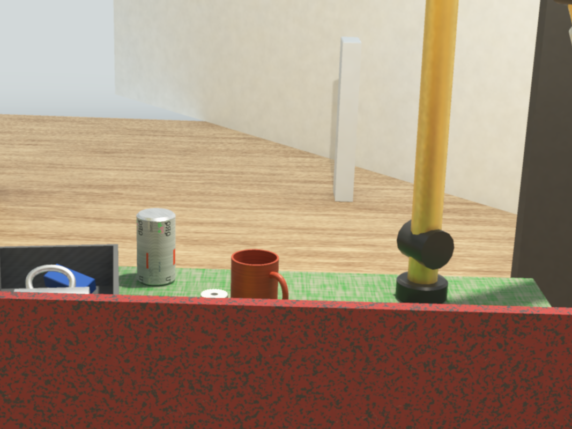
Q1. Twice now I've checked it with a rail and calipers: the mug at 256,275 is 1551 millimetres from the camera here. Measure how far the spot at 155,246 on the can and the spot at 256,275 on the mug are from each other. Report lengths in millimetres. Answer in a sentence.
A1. It comes to 231 millimetres.

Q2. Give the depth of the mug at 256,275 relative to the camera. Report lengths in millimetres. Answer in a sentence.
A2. That's 1551 millimetres.

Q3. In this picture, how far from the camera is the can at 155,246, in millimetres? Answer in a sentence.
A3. The camera is 1697 millimetres from the can at 155,246.

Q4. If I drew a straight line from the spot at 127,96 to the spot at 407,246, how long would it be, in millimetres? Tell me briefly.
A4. Straight line: 5311 millimetres.

